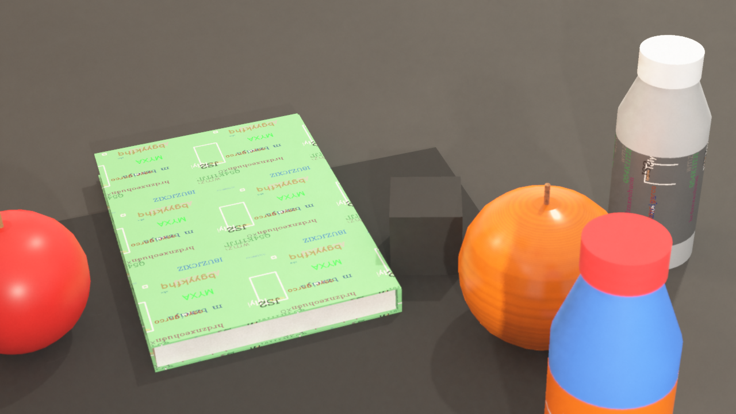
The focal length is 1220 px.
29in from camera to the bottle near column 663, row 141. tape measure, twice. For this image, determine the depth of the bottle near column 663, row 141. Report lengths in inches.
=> 29in
